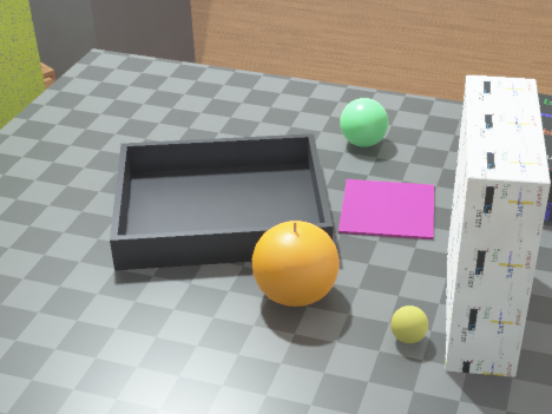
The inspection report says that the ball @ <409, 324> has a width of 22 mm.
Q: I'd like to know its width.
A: 22 mm
